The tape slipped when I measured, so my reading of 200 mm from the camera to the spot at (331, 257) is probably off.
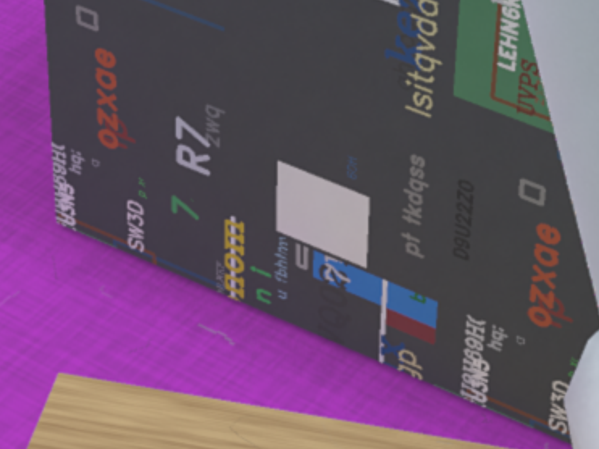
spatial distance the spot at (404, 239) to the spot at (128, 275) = 92 mm
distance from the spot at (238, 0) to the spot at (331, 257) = 74 mm
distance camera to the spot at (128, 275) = 710 mm
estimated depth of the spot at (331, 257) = 671 mm
